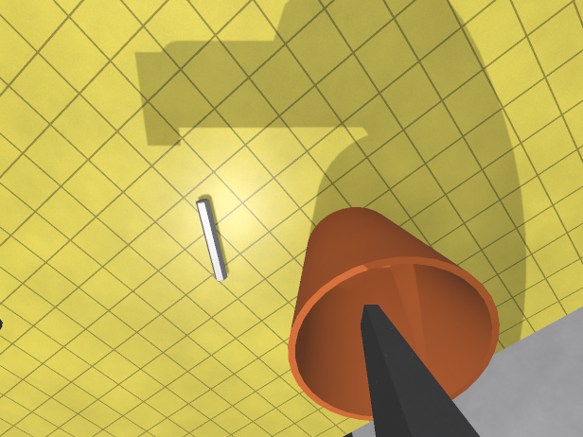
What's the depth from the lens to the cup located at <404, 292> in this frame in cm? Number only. 19.1
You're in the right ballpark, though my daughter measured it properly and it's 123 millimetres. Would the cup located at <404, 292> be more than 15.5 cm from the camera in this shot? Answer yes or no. No.
